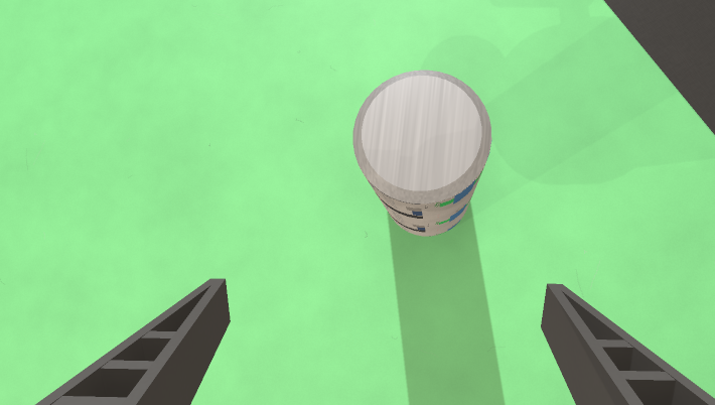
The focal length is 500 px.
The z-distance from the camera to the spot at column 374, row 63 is 0.336 metres.
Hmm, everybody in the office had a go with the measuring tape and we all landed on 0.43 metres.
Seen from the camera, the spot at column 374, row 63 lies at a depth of 0.43 metres.
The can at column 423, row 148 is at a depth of 0.236 metres.
